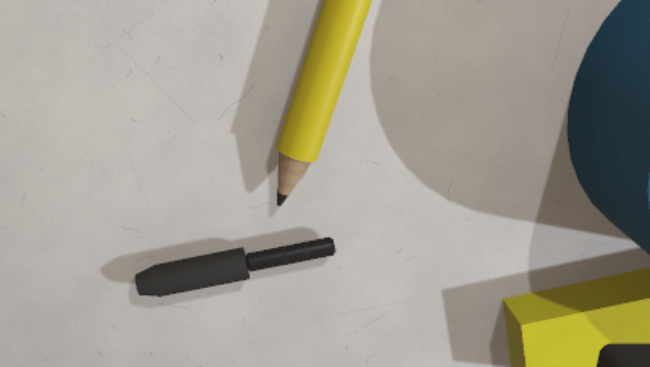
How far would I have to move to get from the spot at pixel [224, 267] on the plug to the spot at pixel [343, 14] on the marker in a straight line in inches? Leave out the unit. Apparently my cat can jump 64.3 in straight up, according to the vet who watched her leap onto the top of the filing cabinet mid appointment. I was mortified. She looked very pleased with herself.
3.6
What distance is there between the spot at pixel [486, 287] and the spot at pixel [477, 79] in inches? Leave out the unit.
3
